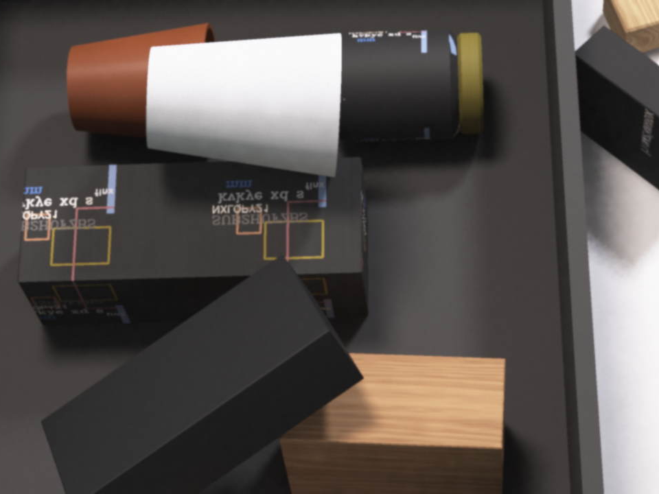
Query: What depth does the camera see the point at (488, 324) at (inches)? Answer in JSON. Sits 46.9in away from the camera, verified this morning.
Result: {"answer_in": 46.9}
